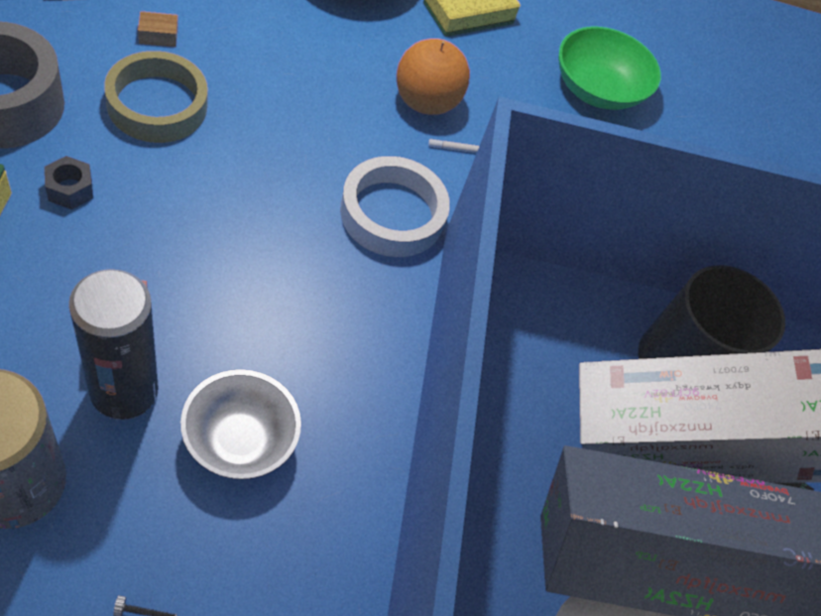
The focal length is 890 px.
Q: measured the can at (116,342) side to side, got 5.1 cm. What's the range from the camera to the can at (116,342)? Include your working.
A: Physical size ~ 5.1 cm (as stated)
Edge pixels: (78, 349), (154, 339)
Size in the image = sqrt((154 - 78)**2 + (349 - 339)**2) = 77 px
Depth = focal length * physical size / size in the image = 890 * 5.1 / 77 = 58.9 cm
